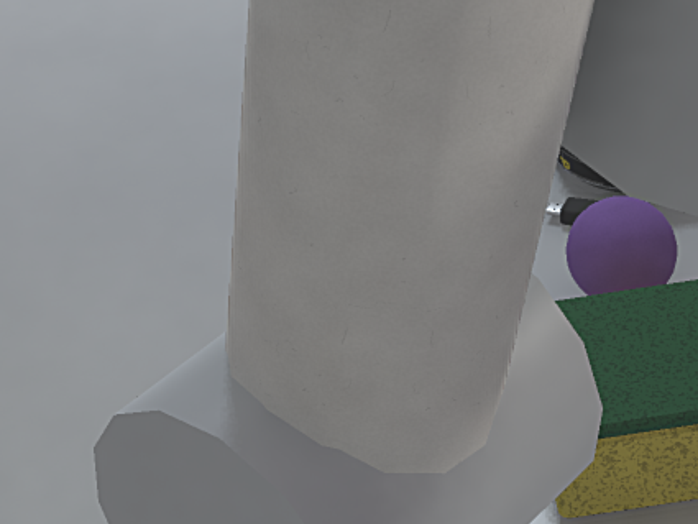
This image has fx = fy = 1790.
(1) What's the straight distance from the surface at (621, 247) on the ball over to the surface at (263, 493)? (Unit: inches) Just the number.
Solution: 11.4
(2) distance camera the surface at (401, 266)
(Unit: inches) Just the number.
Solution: 14.8
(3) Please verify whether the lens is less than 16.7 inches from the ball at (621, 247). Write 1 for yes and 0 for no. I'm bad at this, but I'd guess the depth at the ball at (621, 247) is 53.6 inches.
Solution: 0.
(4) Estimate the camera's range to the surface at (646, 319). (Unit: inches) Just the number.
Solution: 24.5
